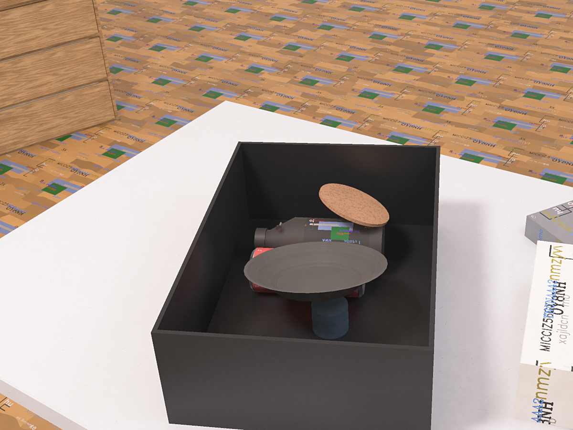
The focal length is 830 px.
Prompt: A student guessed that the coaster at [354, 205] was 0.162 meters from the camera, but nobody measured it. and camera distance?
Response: Approximately 1.01 meters.

